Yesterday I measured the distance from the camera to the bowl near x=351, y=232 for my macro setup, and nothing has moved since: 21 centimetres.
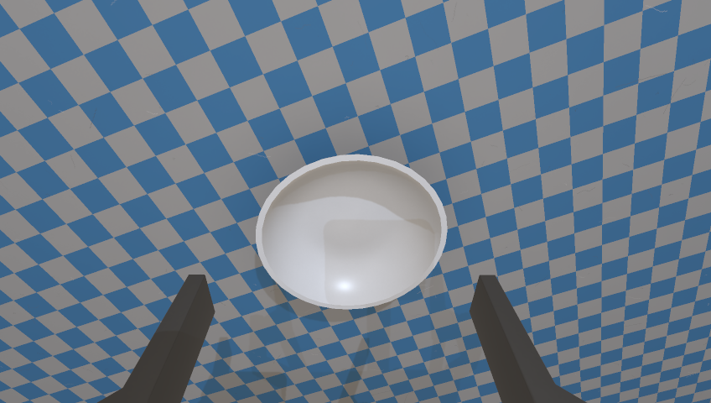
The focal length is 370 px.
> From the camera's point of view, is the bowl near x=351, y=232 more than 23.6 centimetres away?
nope
